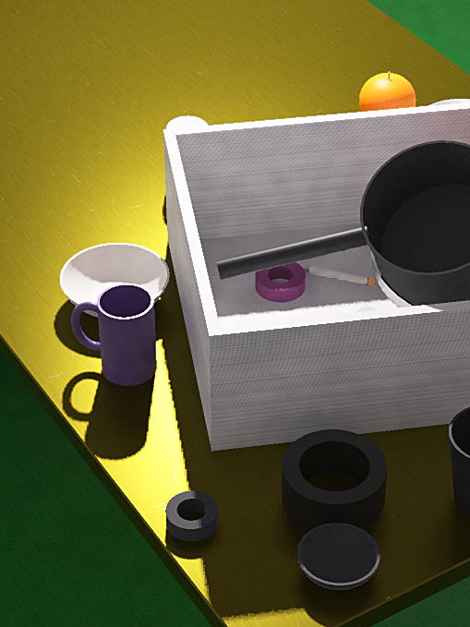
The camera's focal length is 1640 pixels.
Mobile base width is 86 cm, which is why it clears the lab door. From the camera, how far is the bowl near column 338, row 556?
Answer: around 172 cm
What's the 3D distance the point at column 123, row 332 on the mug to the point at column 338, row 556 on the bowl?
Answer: around 37 cm
